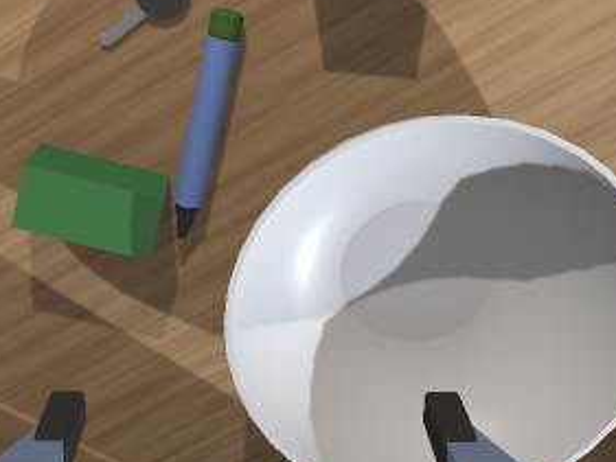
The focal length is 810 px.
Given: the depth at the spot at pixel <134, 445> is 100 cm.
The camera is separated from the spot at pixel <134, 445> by 100 cm.
